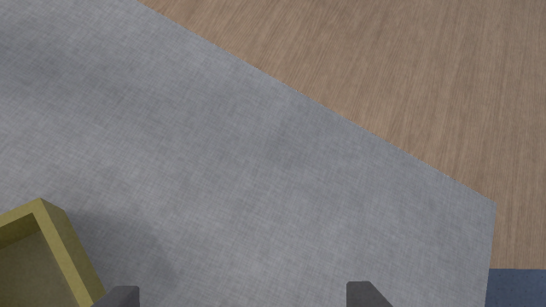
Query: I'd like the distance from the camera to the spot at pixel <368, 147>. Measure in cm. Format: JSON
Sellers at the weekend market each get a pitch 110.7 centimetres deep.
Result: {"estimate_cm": 38.2}
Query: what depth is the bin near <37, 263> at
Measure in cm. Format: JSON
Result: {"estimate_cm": 25.4}
